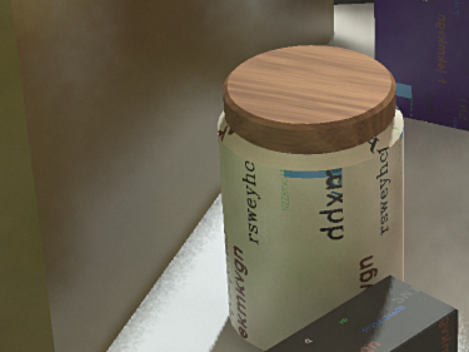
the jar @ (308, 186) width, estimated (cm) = 8
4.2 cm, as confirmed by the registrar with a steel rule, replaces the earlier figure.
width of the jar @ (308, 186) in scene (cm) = 4.2
